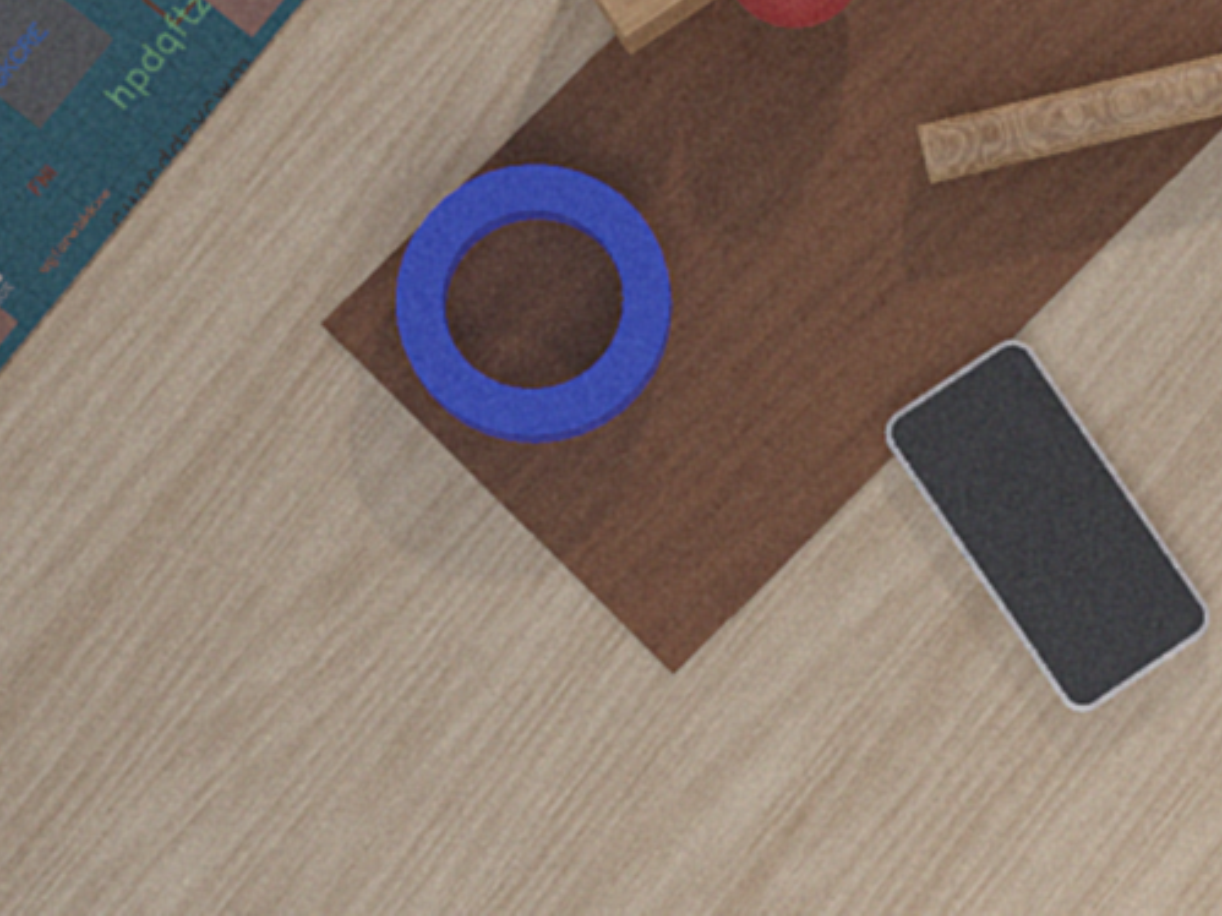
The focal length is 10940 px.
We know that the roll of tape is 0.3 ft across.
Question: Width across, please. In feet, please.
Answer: 0.3 ft.

